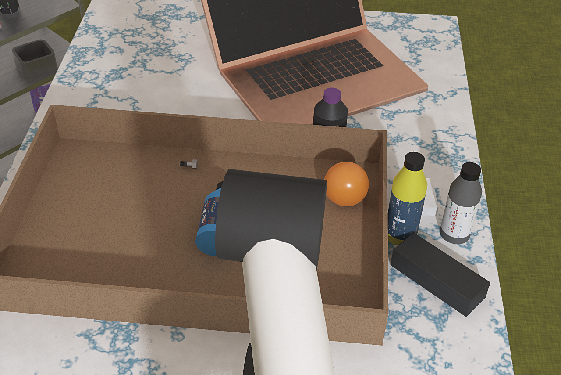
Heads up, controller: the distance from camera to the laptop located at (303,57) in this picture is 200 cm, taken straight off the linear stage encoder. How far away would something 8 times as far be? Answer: That would be 1600 cm.
